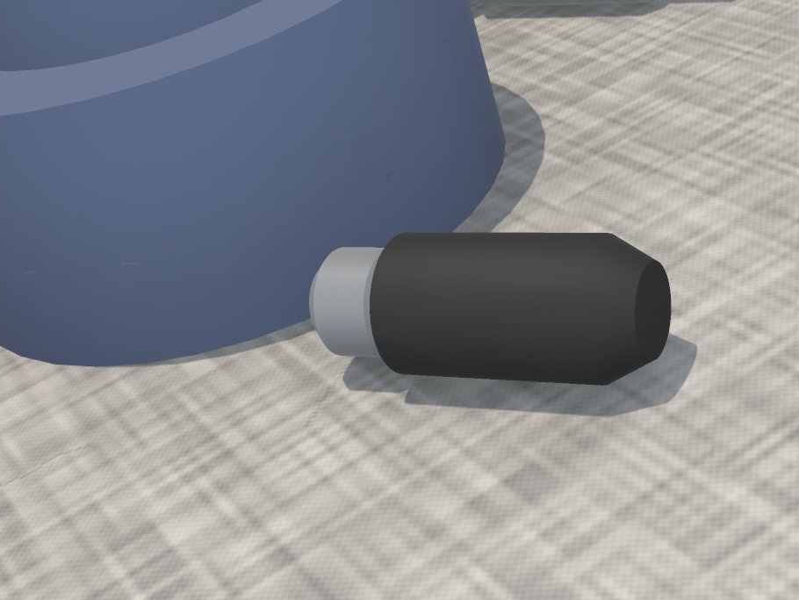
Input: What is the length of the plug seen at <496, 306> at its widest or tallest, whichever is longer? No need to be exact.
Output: 2 inches
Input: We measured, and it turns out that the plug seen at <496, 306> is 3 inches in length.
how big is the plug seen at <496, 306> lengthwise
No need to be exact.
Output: 3 inches
